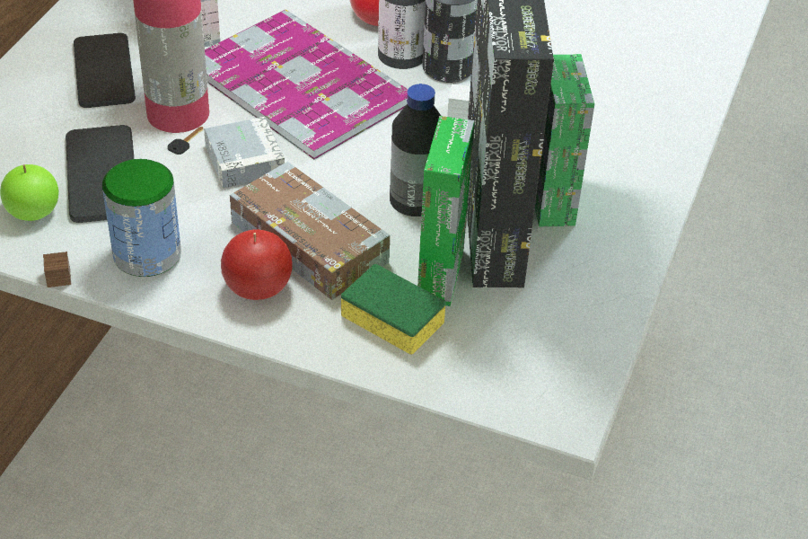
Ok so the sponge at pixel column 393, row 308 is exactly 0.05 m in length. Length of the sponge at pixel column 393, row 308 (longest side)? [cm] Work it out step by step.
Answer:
True size = 5.0 cm (your figure)
Answer: 5.0 cm
